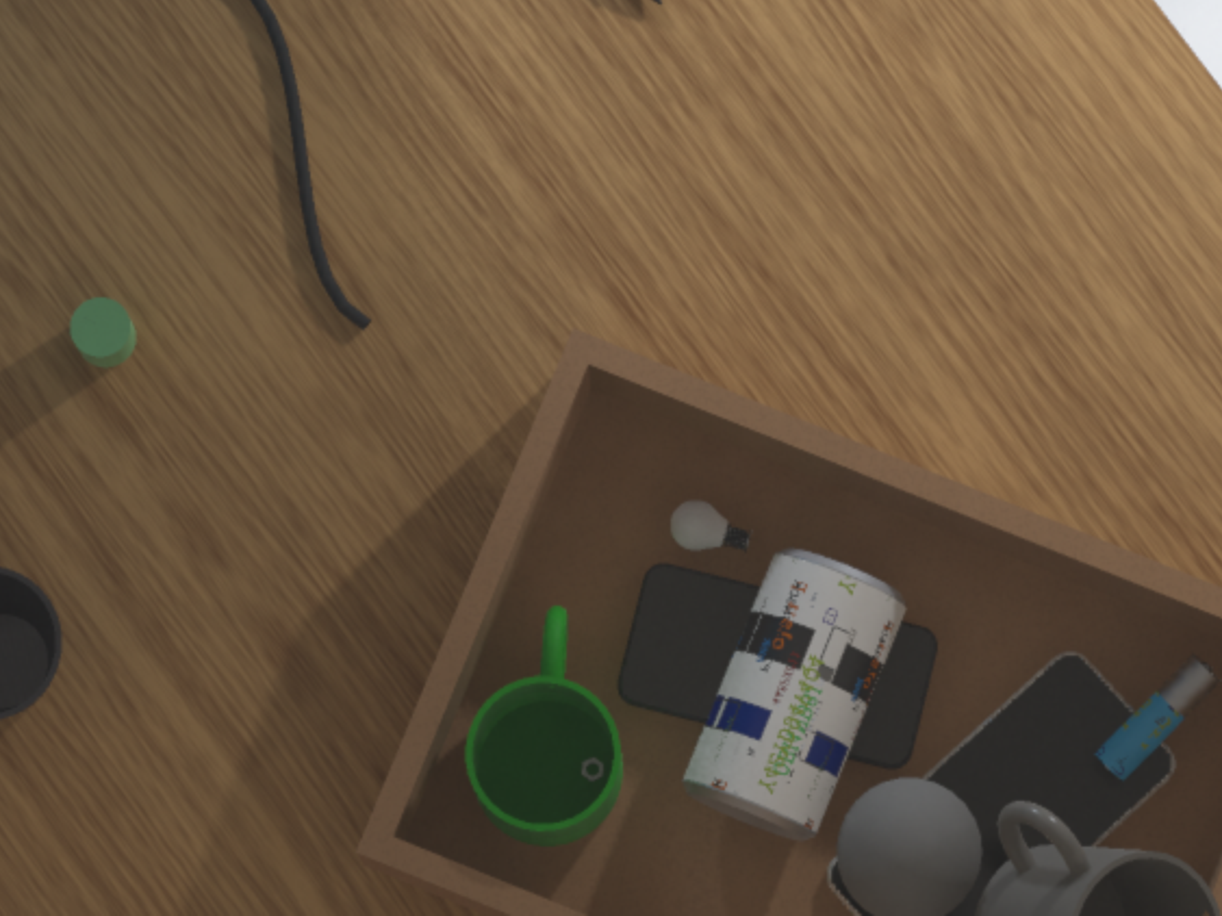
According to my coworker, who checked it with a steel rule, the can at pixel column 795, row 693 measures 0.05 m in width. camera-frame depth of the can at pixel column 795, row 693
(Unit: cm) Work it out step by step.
Physical span: about 5.0 cm (given)
Edges: (730, 667), (861, 720)
Span in pixels = sqrt((861 - 730)^2 + (720 - 667)^2) = 141 px
Focal length: about 6590 px
Depth = focal length * physical span / span in pixels = 6590 * 5.0 / 141 = 233.7 cm
